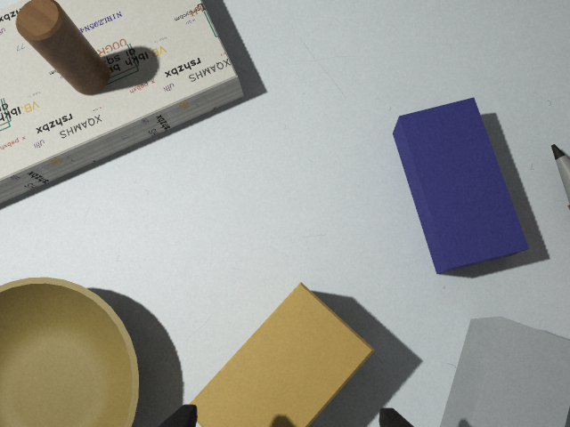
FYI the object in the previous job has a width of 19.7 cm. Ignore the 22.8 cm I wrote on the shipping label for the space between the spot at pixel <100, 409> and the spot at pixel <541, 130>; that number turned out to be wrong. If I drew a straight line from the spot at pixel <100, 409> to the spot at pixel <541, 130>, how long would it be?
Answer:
26.5 cm
